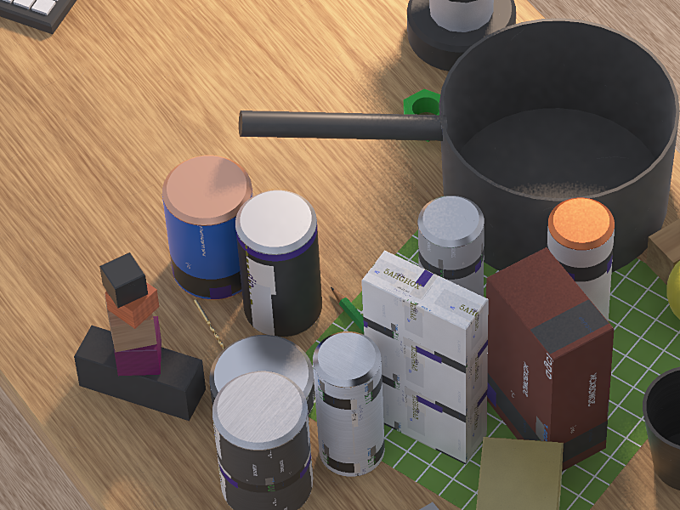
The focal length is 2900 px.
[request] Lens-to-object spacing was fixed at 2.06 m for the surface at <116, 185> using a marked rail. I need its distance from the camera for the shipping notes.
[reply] 2.06 m
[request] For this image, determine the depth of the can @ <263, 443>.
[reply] ~1.81 m
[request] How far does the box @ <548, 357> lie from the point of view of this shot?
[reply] ~1.79 m
